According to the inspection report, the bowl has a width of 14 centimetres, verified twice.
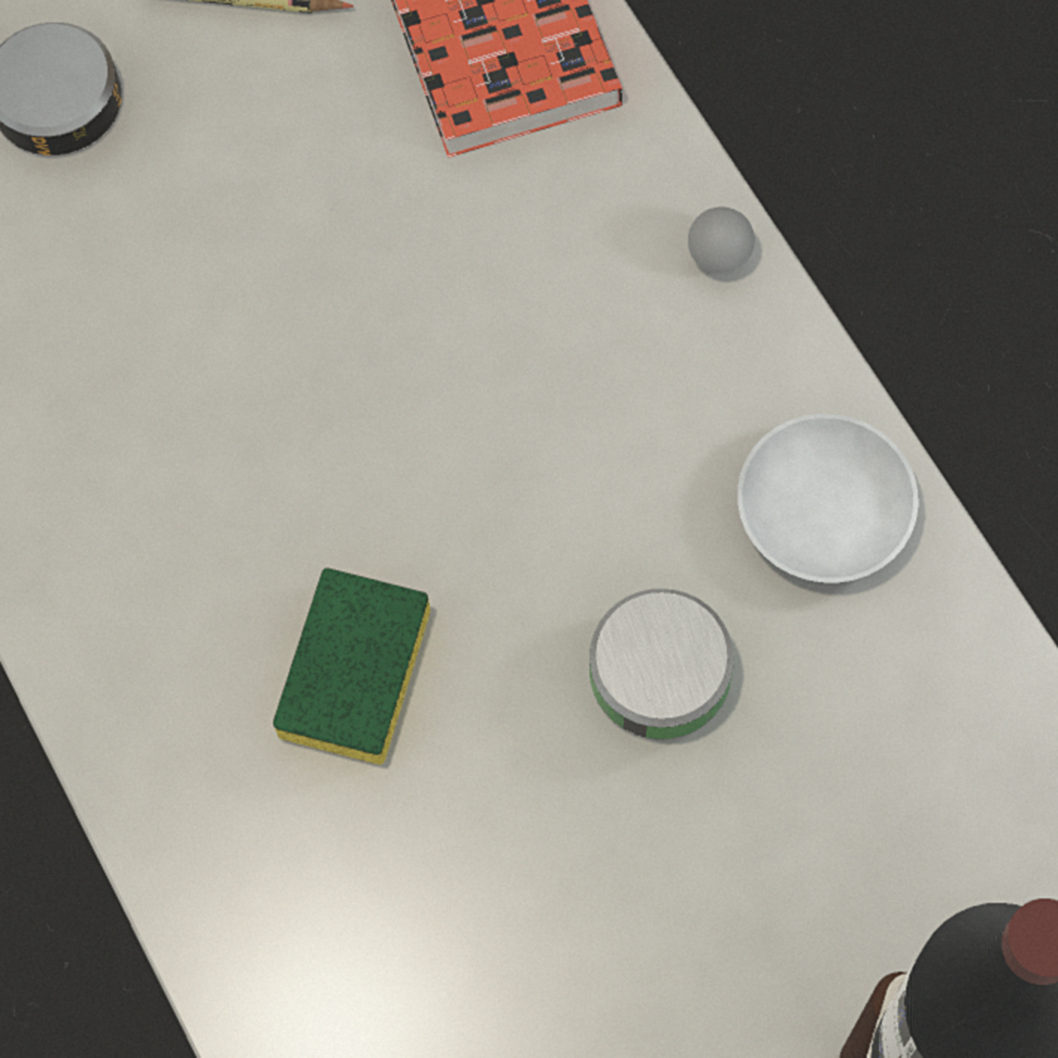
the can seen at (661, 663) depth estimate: 192 centimetres
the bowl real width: 14 centimetres
